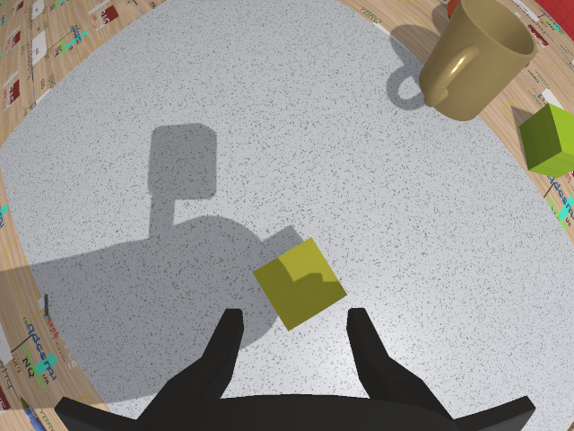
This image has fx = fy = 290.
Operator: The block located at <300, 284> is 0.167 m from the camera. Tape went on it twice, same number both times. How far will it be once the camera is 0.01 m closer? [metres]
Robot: 0.157 m.
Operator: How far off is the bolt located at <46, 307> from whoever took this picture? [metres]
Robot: Approx. 0.197 m.
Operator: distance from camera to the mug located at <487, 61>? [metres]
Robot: Approx. 0.158 m.
